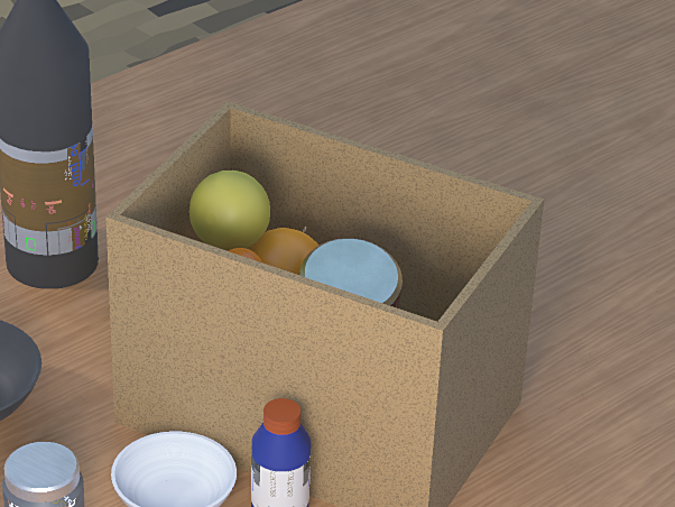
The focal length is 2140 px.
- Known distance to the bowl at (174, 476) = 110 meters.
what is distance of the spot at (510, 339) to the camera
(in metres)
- 1.81 meters
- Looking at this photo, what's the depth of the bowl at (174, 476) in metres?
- Roughly 1.8 meters. The 110 meters figure must have the wrong number or unit.
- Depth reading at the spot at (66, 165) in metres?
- 1.94 meters
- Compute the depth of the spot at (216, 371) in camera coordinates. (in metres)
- 1.77 meters
